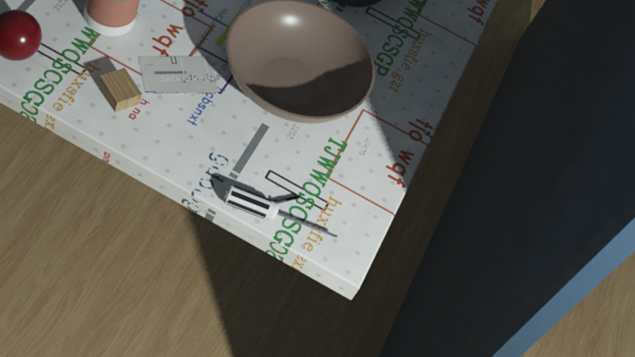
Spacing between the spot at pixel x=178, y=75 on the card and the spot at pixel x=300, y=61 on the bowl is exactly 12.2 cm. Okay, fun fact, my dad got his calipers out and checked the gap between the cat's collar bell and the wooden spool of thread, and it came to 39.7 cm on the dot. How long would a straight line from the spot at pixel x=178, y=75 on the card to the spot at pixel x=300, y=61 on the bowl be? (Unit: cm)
12.2
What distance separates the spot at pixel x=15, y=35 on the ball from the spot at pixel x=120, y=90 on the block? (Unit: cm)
9.9
